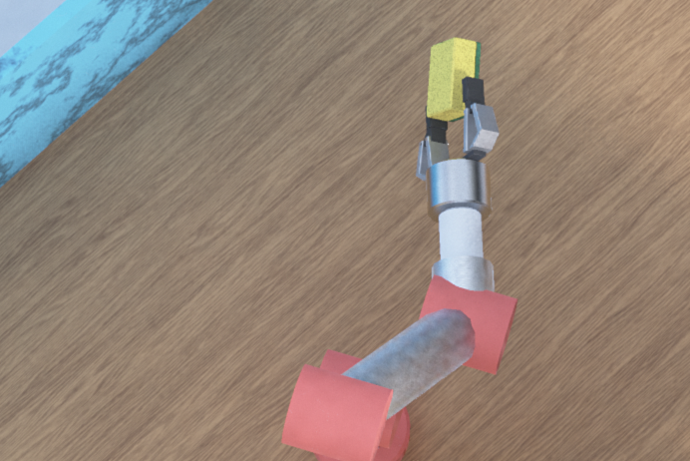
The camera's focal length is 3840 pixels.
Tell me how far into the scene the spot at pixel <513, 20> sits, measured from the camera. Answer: 4.65 m
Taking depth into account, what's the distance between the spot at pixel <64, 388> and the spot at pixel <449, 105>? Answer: 0.57 m
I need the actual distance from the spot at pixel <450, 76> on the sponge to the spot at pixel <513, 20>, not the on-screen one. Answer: 0.26 m
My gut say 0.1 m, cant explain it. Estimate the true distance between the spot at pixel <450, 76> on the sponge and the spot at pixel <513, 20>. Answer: 0.26 m
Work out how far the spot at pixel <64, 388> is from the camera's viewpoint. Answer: 4.53 m
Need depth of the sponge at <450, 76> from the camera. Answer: 4.42 m
